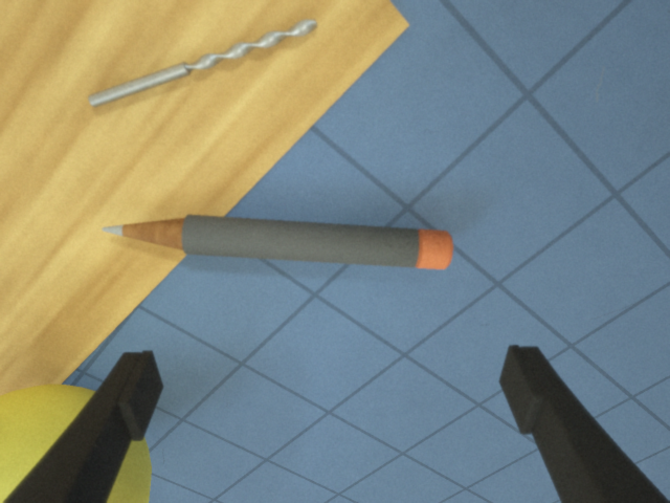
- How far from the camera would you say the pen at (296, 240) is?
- 11.8 cm
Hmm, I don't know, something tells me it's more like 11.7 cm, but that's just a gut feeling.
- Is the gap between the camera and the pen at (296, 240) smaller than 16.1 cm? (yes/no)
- yes
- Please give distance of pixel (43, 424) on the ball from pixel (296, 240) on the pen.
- 8.9 cm
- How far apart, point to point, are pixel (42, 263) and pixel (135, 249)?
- 3 cm
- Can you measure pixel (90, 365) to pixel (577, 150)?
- 17 cm
